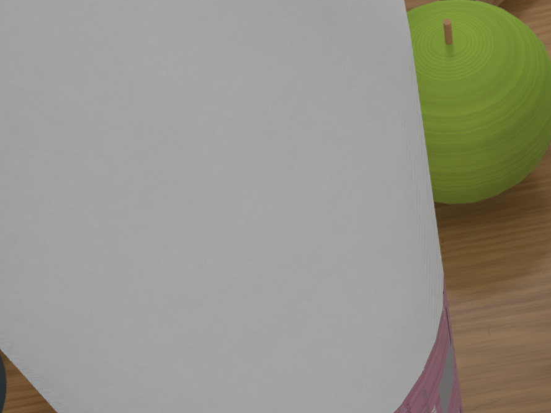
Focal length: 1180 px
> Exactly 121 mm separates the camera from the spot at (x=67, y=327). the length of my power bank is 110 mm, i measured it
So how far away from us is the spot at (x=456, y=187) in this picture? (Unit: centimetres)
28.6 cm
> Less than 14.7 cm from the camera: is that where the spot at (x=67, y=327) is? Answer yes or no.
yes
